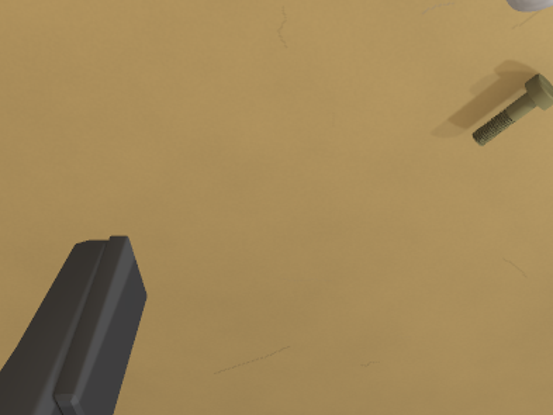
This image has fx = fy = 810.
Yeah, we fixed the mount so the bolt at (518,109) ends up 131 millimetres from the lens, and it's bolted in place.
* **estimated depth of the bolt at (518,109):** 131 millimetres
